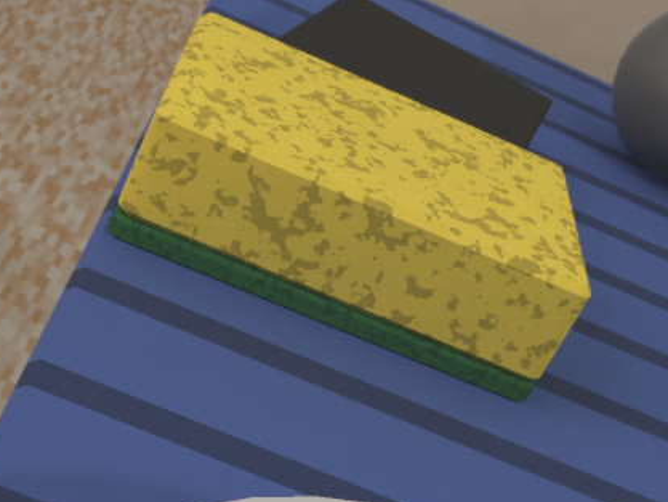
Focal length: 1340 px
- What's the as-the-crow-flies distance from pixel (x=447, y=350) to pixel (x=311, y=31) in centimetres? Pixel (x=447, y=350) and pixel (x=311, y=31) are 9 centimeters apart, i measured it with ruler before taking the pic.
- 9 cm
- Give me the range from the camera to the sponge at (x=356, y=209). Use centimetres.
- 21.2 cm
